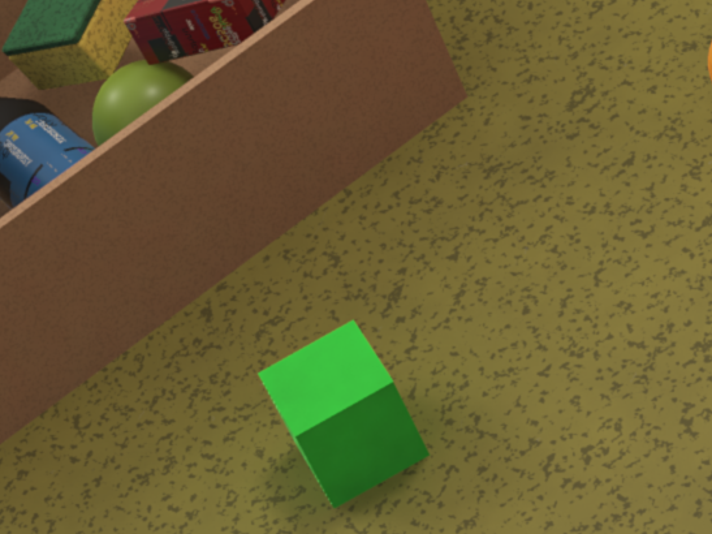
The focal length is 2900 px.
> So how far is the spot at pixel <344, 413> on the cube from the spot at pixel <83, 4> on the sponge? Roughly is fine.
They're about 0.4 m apart.
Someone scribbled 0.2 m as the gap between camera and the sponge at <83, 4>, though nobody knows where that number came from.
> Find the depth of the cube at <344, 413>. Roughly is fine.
Estimated at 1.4 m.
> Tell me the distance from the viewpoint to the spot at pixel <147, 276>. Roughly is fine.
1.6 m or so.
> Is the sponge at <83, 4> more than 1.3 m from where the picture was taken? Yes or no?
yes
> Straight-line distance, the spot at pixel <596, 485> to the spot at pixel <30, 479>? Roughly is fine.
Roughly 0.3 m.
